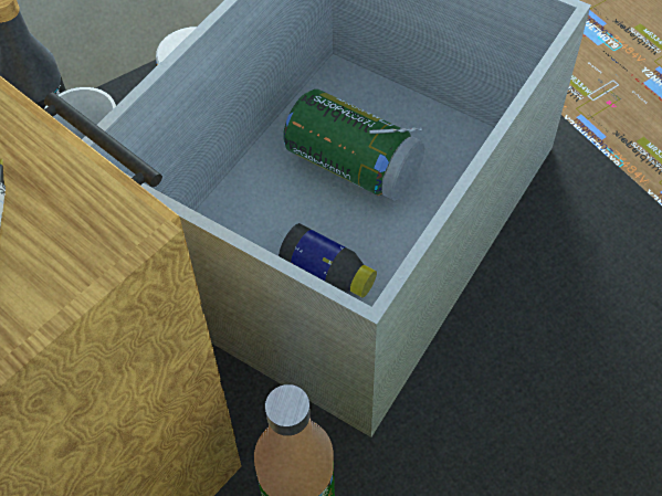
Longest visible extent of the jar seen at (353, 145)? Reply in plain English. 0.151 m, roughly.
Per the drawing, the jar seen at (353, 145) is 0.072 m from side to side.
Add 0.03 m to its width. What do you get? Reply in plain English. That comes to 0.102 m.
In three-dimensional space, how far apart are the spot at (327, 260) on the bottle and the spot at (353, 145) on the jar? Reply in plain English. Straight line: 0.125 m.
